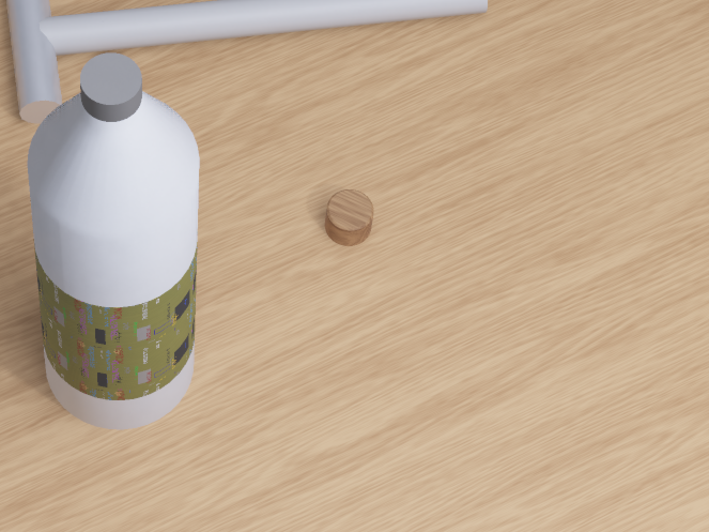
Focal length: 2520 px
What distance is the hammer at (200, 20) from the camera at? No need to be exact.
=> ~5ft
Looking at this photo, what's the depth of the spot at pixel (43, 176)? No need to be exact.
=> ~4ft
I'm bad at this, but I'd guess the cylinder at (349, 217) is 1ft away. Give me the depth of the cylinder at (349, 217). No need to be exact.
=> ~5ft
